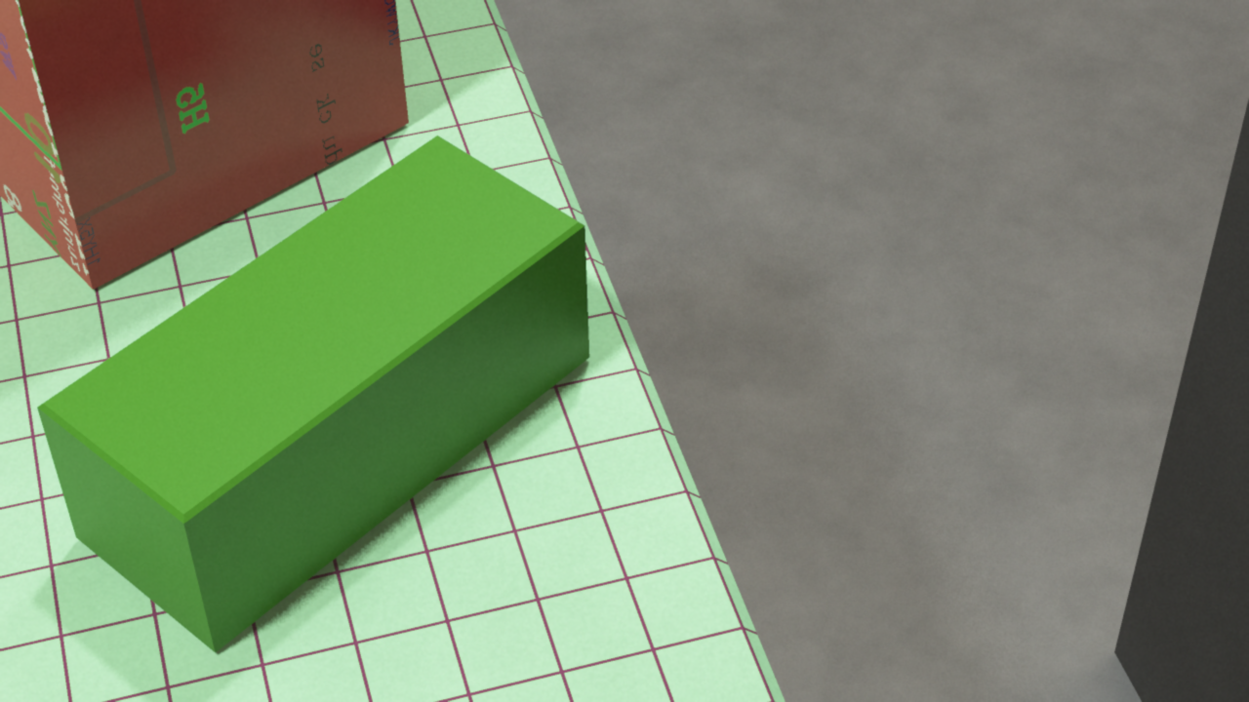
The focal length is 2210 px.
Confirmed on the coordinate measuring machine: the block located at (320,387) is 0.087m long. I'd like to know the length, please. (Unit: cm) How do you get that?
Actual size ≈ 8.7 cm, as given
Answer: 8.7 cm
